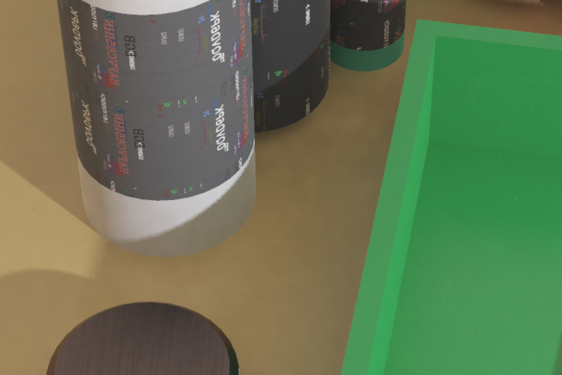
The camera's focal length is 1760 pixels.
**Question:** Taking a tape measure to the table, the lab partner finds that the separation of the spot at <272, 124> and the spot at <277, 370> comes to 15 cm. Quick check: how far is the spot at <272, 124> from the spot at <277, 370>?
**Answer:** 15 cm

